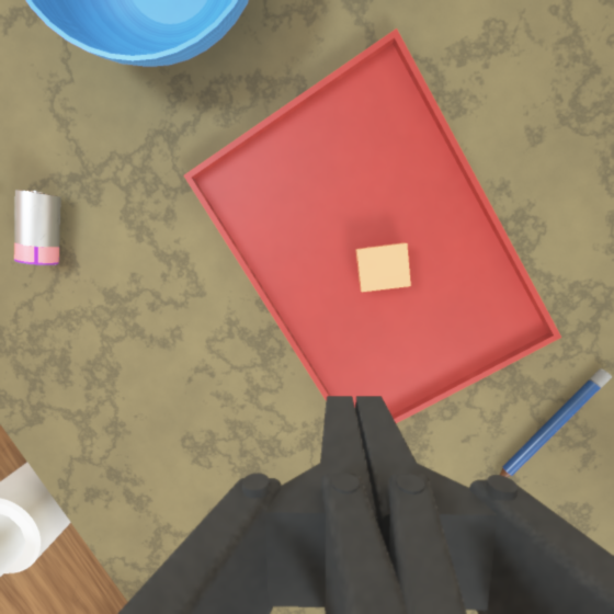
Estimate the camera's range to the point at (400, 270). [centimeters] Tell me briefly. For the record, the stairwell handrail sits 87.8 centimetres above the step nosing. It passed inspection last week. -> The point at (400, 270) is at a depth of 32.4 centimetres.
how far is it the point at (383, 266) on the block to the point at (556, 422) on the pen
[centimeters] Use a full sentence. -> A straight line from the point at (383, 266) on the block to the point at (556, 422) on the pen would be 21.5 centimetres long.
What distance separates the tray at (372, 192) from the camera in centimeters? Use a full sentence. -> The camera is separated from the tray at (372, 192) by 33.4 centimetres.
